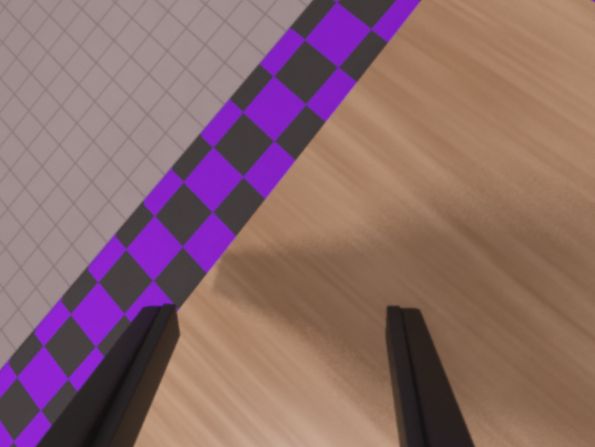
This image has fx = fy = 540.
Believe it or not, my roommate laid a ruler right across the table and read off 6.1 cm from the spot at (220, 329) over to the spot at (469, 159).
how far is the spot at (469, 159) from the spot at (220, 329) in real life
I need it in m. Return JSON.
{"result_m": 0.061}

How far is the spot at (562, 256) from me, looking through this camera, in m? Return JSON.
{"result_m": 0.094}

